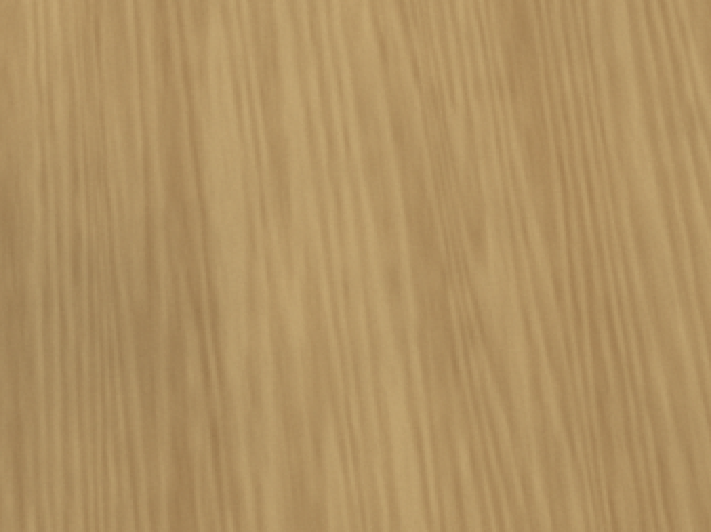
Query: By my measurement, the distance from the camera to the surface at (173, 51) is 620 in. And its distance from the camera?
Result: It looks closer to 7.3 in, so I'd double-check that 620 in.
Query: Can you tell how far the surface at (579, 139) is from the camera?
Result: 6.4 in.
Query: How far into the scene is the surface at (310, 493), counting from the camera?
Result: 6.4 in.
